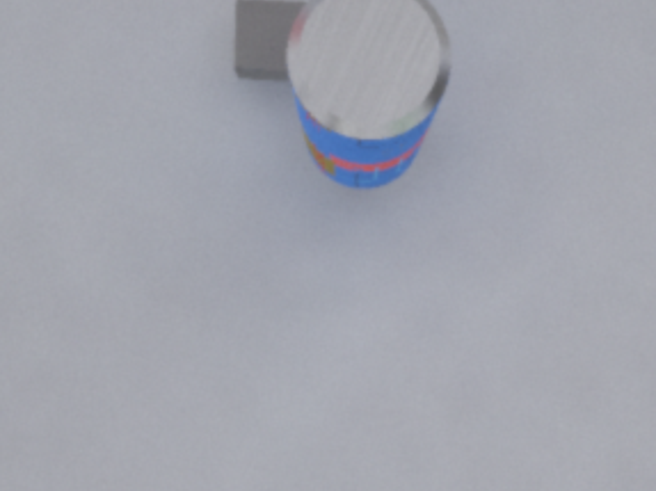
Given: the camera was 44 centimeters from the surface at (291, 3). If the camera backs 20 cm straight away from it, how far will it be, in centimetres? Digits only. 64
